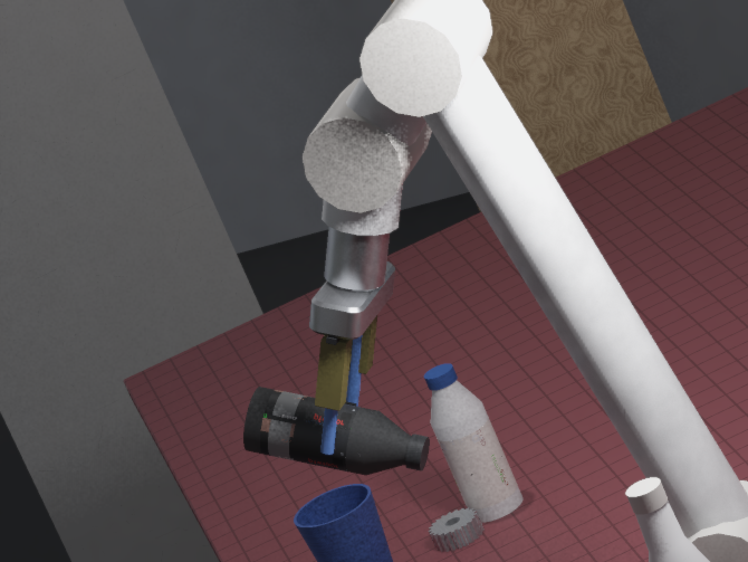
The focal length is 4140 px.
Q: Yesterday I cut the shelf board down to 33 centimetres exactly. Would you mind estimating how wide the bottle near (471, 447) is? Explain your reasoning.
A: Depth: about 402.0 cm
Endpoints: (444, 452), (494, 430)
Span in pixels = sqrt((494 - 444)^2 + (452 - 430)^2) = 55 px
Physical span = depth * span in pixels / focal length = 402.0 * 55 / 4140 = 5.3 cm
